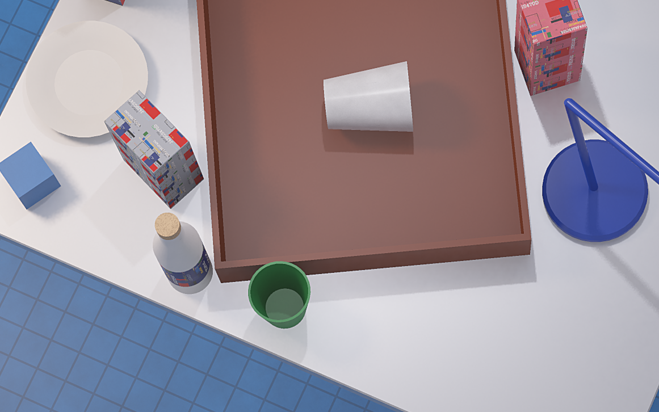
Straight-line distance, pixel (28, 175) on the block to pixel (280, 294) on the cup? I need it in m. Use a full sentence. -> The straight-line distance between pixel (28, 175) on the block and pixel (280, 294) on the cup is 0.36 meters.
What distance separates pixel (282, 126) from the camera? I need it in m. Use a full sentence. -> Measured from the camera, pixel (282, 126) is 2.98 meters away.
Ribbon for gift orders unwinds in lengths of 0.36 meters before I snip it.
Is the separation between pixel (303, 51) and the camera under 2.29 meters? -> No
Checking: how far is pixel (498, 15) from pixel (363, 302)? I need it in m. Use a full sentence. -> In the real scene, pixel (498, 15) and pixel (363, 302) are separated by 0.42 meters, point to point.
